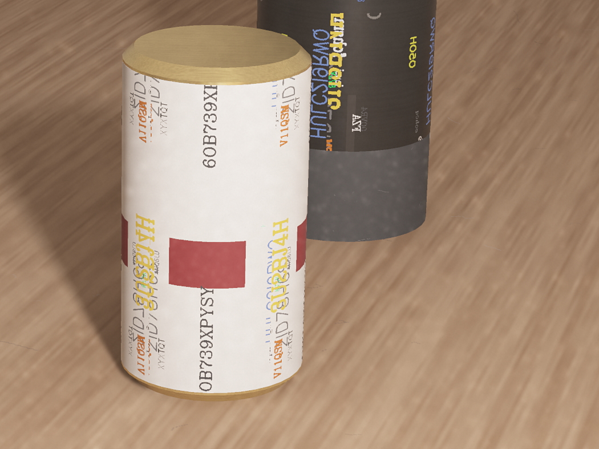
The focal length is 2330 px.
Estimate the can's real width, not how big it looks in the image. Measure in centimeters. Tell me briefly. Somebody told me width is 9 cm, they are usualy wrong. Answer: Around 6.5 centimetres, I'd say.
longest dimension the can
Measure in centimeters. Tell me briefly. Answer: Estimated 13.3 centimetres.
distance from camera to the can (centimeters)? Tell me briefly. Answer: I'd estimate 79.4 centimetres.
